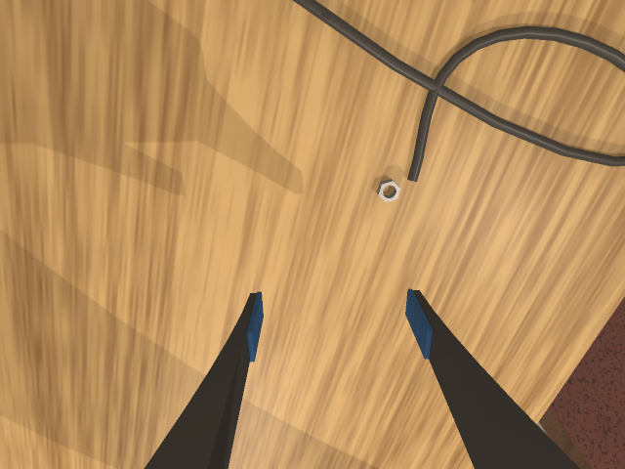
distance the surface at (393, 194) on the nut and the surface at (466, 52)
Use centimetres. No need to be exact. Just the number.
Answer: 9
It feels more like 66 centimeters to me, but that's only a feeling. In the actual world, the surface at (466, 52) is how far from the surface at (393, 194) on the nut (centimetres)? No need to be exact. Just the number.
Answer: 9
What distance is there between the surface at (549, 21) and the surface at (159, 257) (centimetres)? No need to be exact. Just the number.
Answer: 29
